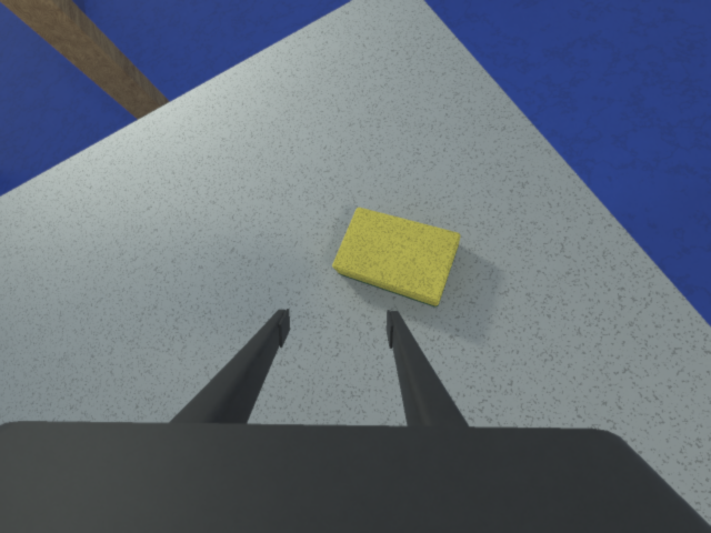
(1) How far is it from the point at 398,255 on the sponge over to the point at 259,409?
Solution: A straight line from the point at 398,255 on the sponge to the point at 259,409 would be 7.3 inches long.
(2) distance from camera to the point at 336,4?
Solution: The range from the camera to the point at 336,4 is 56.6 inches.
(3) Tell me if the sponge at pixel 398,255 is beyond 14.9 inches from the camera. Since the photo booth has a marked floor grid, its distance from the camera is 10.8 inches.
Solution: No.
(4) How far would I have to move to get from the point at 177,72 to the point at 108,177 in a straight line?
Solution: The direct distance between the point at 177,72 and the point at 108,177 works out to 58.3 inches.
